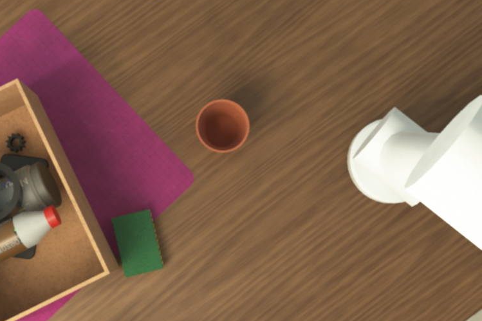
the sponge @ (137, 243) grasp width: 0.06 m
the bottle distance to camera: 1.32 m
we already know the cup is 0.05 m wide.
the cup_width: 0.05 m
